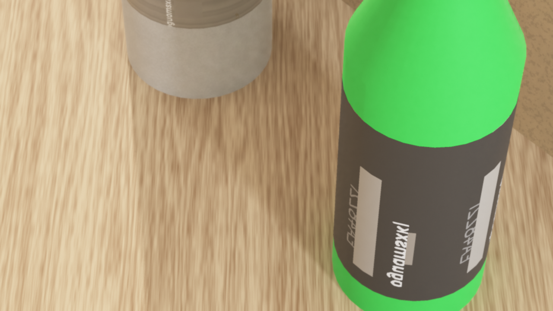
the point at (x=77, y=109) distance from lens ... 581 mm
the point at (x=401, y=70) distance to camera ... 426 mm
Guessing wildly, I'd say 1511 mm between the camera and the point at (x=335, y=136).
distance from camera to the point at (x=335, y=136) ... 572 mm
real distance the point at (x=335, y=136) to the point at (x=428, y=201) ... 116 mm
